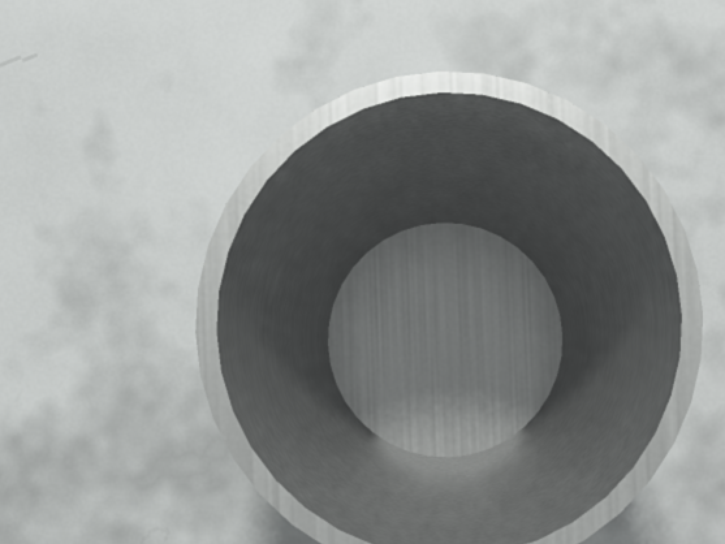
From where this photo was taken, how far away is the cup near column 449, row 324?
40cm
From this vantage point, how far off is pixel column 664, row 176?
40.4cm
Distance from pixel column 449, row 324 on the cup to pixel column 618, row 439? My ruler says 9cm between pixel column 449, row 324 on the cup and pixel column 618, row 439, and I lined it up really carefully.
9cm
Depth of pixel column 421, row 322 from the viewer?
41.5cm
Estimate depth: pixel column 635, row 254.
33.2cm
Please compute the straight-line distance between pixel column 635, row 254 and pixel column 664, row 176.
9cm
